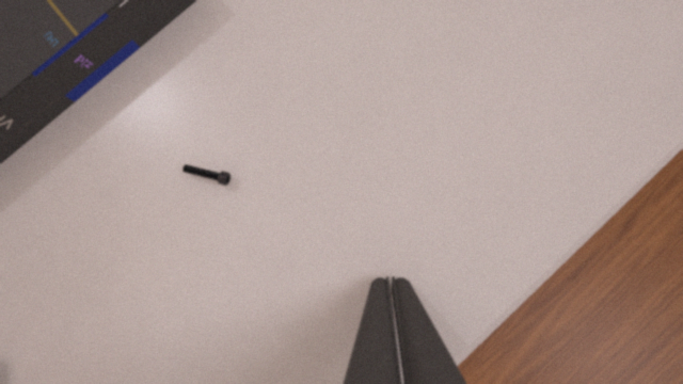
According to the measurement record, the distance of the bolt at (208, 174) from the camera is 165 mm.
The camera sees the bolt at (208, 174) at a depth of 165 mm.
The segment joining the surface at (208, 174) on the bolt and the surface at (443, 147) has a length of 84 mm.
